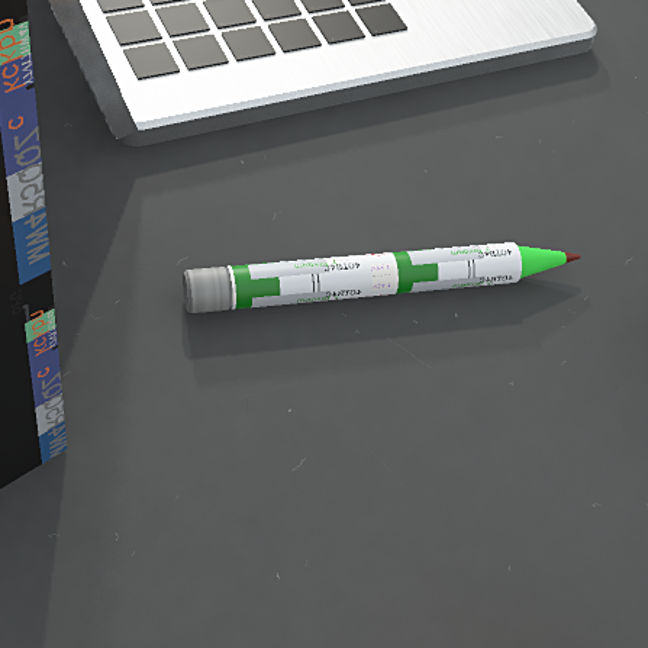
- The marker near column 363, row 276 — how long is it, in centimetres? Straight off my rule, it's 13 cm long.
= 13
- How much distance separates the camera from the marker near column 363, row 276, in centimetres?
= 36.4
